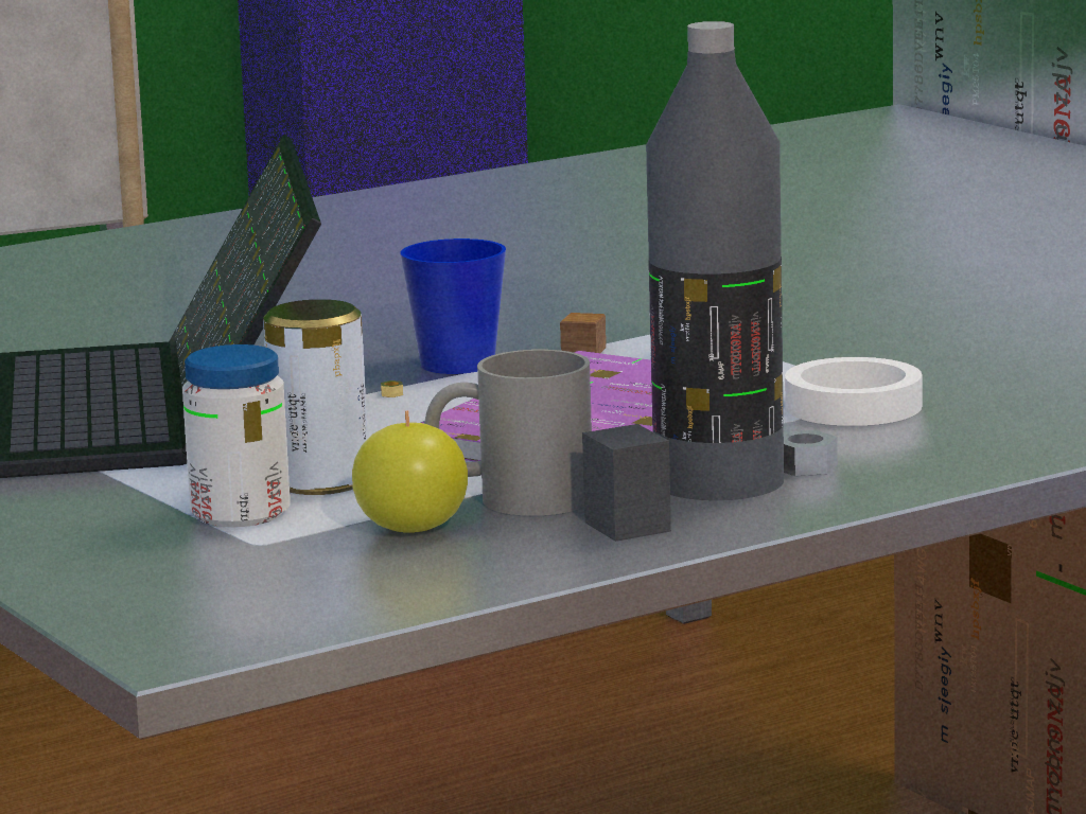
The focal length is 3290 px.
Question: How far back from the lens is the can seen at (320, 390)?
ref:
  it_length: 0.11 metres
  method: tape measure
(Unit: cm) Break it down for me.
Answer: True span = 11.0 cm (your figure)
Opposite edges: (311, 300), (322, 494)
Apparent span = √((322 − 311)² + (494 − 300)²) = 194 px
Distance = focal length × true span / apparent span = 3290 × 11.0 / 194 = 186.5 cm
